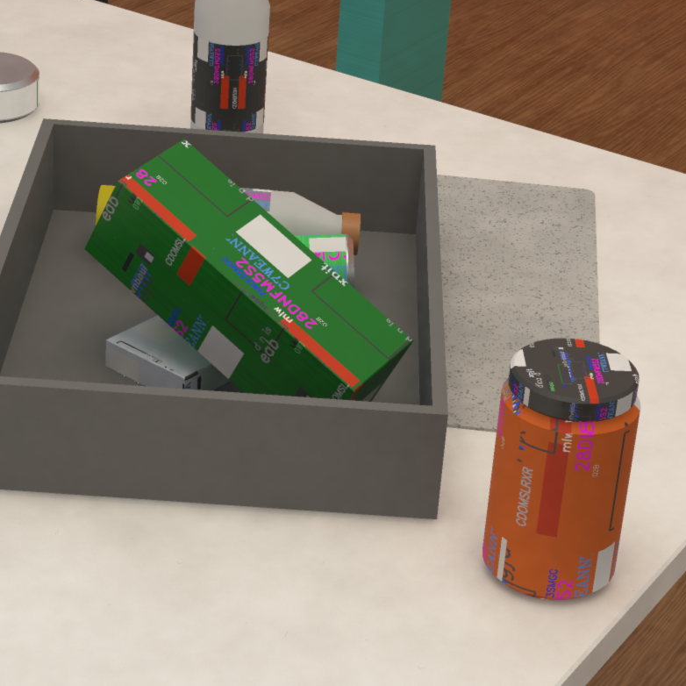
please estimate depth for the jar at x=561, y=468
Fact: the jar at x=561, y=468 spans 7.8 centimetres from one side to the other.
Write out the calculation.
Physical span ~ 7.8 cm (from the question)
Opposite edges: (493, 458), (628, 479)
Apparent span = sqrt((628 - 493)**2 + (479 - 458)**2) = 137 px
Focal length ~ 2110 px
Distance from the camera = focal length * physical span / apparent span = 2110 * 7.8 / 137 = 120.1 cm
